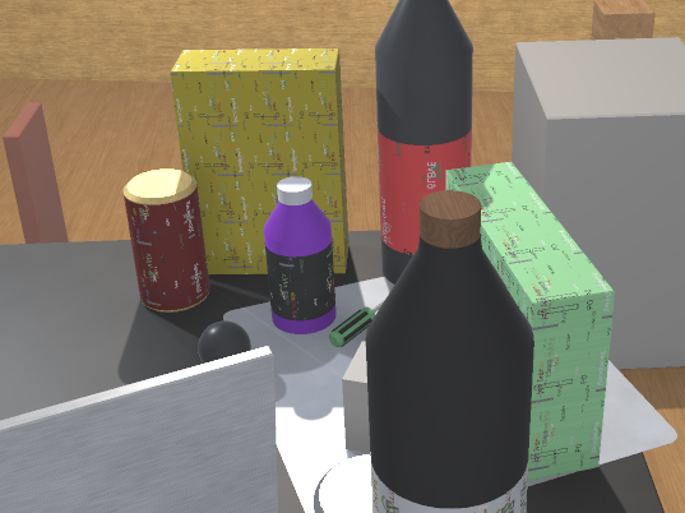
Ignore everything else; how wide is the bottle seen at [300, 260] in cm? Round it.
6 centimeters
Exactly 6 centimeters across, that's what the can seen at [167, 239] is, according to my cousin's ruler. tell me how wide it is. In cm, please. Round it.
6 centimeters
